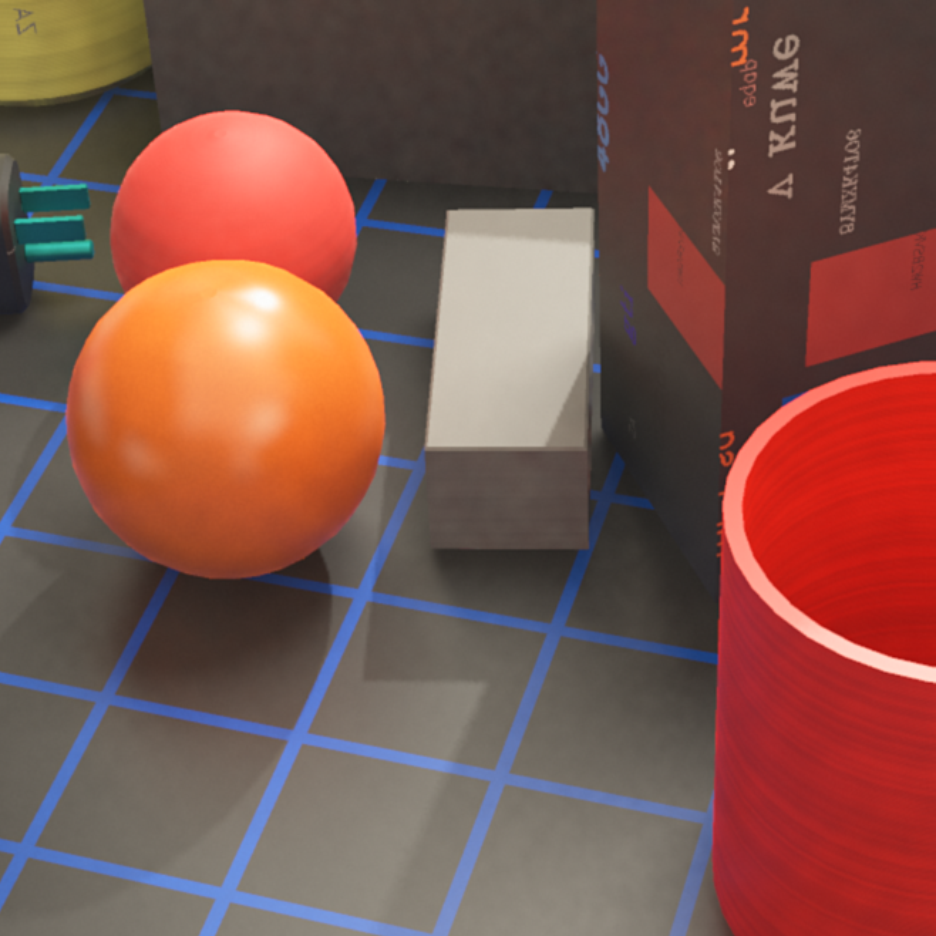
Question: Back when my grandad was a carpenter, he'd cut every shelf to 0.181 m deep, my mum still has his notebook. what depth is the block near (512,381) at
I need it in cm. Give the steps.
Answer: Real size: about 3.4 cm
Opposite edges: (432, 377), (592, 381)
Size in pixels = sqrt((592 - 432)^2 + (381 - 377)^2) = 160 px
Focal length: about 2660 px
Depth = focal length * real size / size in pixels = 2660 * 3.4 / 160 = 56.5 cm
